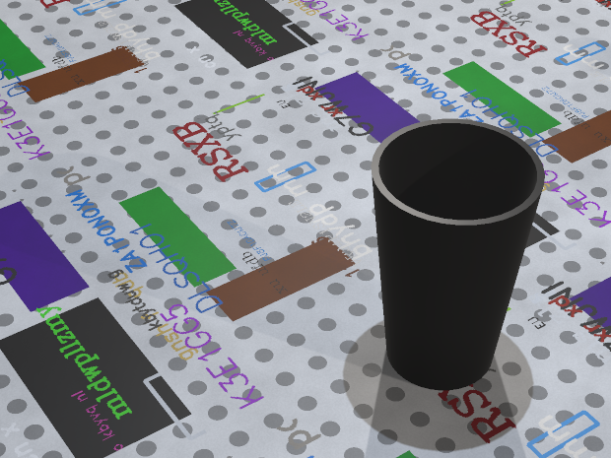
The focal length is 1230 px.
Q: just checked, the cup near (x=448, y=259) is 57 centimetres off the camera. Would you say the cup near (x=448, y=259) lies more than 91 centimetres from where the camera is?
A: Nope
